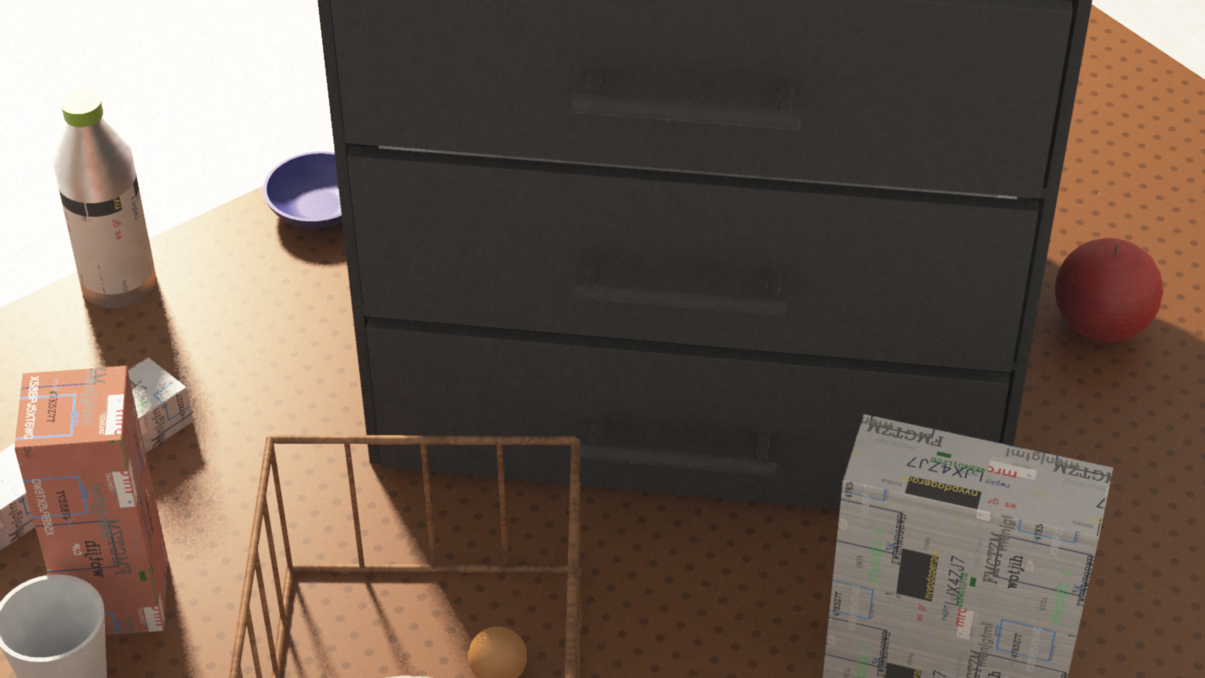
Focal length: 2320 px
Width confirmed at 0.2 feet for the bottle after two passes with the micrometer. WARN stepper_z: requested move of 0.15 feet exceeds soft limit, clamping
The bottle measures 0.2 feet across.
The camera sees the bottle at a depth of 6 feet.
